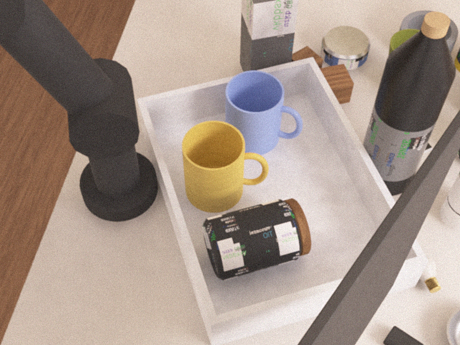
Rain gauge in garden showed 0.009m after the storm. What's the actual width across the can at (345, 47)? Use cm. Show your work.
Distance from the camera ≈ 114.1 cm
Edges: (321, 41), (368, 53)
Span in the image = sqrt((368 - 321)^2 + (53 - 41)^2) = 49 px
Focal length ≈ 650 px
Actual span = distance from the camera * span in the image / focal length = 114.1 * 49 / 650 = 8.6 cm
